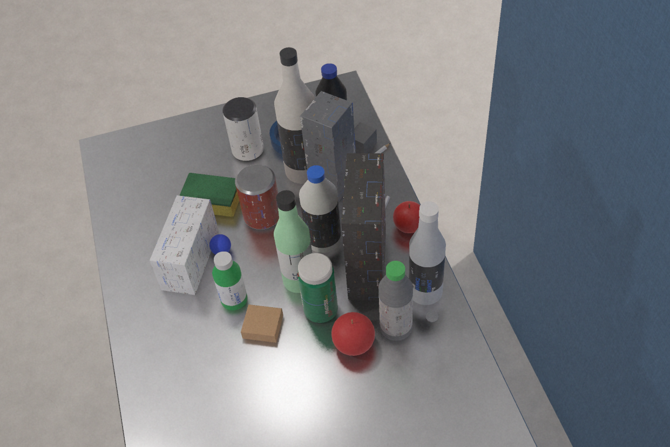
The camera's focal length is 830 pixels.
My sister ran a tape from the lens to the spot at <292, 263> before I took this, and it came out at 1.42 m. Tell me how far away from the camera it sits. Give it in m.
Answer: 1.42 m.
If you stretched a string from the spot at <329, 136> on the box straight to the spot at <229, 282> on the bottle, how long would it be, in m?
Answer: 0.31 m.
